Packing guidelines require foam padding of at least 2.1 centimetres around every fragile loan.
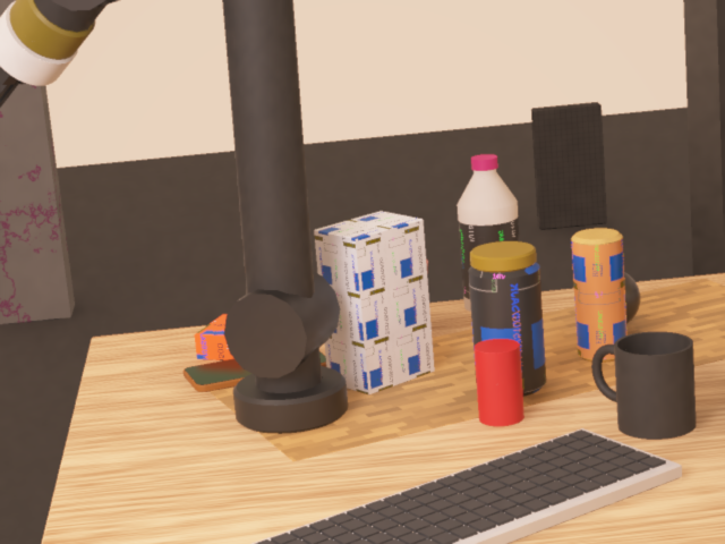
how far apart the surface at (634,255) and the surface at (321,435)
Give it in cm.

Approx. 303 centimetres.

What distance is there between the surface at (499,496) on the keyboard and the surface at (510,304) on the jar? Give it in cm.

Approx. 30 centimetres.

